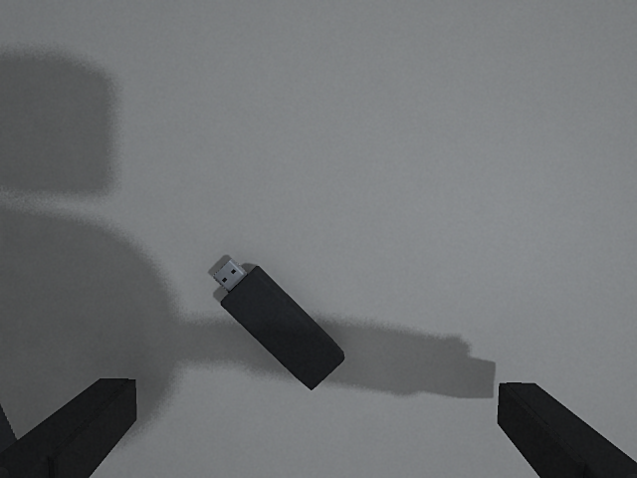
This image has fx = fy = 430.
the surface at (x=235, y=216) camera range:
0.13 m
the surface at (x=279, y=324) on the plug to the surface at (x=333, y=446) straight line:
0.05 m
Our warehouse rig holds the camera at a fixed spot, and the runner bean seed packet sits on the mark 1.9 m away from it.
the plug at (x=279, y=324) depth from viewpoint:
0.13 m
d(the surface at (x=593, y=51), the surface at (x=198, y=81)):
0.12 m
